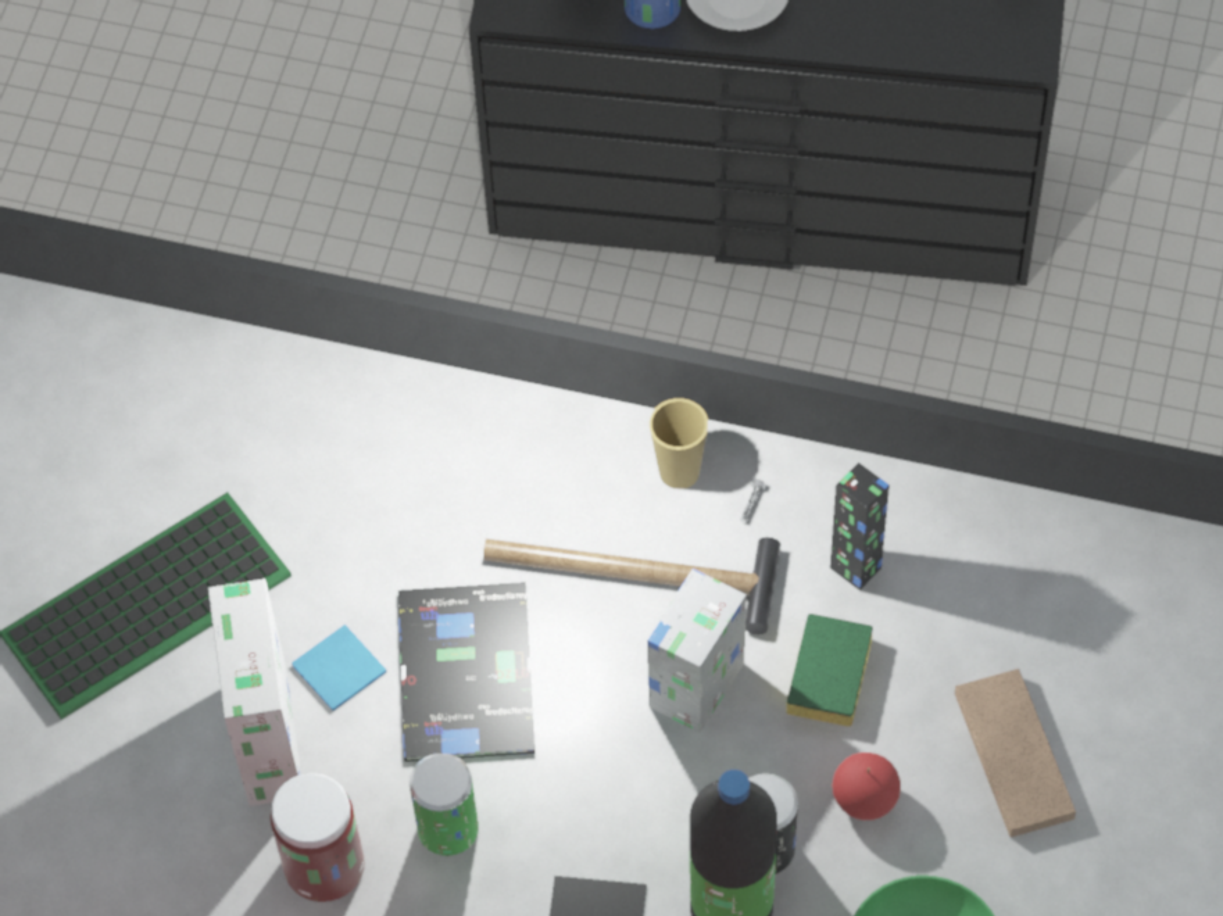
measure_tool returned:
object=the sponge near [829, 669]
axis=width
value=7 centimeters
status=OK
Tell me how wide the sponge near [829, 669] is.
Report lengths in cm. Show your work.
True span ≈ 7.0 cm, as given
No estimate is needed, so the answer is 7.0 cm.
